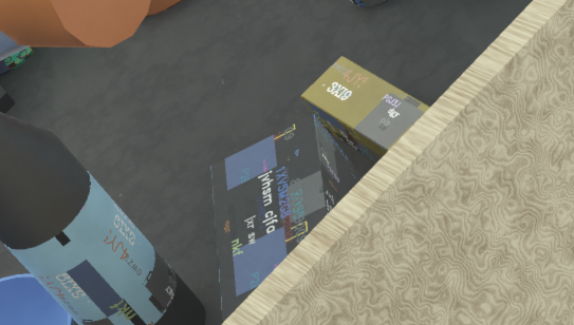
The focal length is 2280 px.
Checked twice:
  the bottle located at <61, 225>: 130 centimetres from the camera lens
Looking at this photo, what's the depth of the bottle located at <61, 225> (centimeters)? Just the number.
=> 130
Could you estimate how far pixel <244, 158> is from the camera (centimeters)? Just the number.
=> 134
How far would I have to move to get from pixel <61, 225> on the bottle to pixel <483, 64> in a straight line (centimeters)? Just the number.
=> 39
